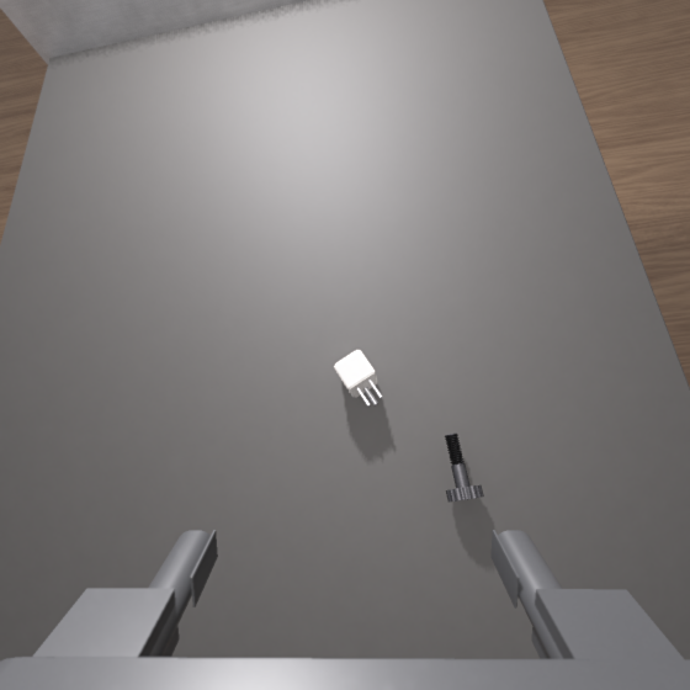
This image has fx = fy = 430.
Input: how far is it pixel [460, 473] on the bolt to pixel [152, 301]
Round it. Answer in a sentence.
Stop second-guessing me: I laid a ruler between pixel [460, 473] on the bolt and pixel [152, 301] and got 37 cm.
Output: I get 37 cm.
